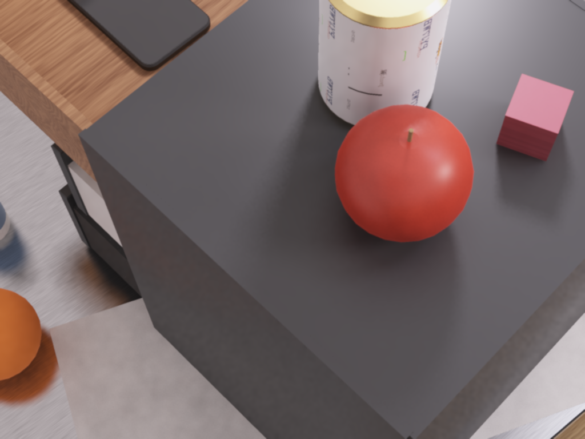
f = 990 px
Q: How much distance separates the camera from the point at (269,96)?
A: approximately 63.6 centimeters
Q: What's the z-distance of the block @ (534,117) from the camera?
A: approximately 58.7 centimeters
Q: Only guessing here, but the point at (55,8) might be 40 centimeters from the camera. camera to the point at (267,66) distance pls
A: approximately 64.6 centimeters
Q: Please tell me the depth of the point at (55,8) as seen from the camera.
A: approximately 80.9 centimeters
